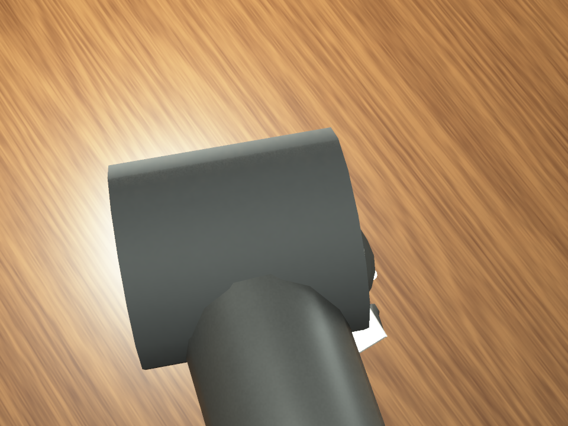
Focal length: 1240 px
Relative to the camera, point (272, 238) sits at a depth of 33.9 cm.
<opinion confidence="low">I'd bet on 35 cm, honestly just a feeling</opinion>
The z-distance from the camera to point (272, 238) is 33.9 cm.
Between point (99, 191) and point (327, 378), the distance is 64.6 cm.
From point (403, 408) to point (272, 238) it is 57.7 cm.
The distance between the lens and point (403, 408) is 89.3 cm.
